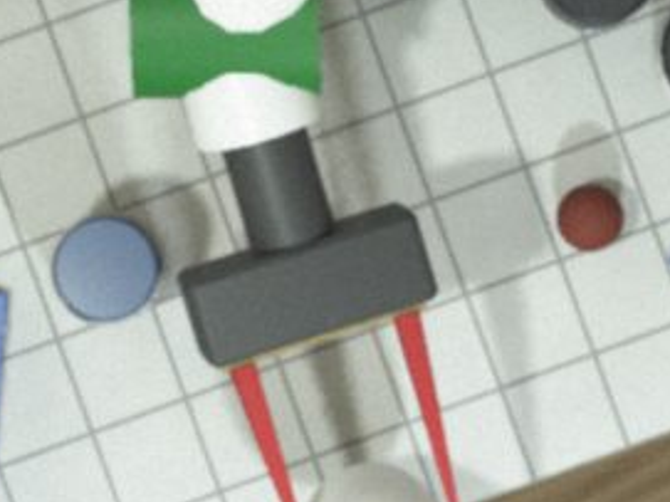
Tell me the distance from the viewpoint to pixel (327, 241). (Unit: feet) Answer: 12.5 feet
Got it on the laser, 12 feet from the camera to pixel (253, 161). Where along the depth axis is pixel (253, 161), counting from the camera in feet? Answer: 12 feet
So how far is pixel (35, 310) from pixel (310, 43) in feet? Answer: 1 foot
